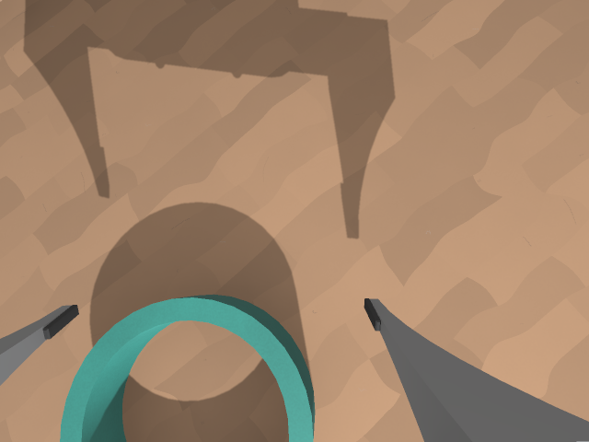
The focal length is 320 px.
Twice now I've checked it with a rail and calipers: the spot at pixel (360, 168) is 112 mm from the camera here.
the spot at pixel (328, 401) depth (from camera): 100 mm
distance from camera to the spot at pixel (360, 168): 112 mm
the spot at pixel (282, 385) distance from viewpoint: 85 mm
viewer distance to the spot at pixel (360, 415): 98 mm
